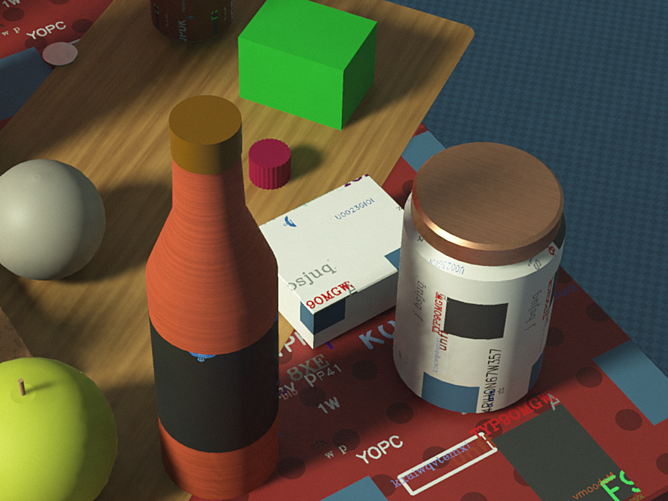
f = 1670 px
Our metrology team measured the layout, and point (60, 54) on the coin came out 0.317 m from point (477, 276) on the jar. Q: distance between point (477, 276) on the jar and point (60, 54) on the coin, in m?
0.317 m

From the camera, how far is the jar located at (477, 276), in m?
0.658 m

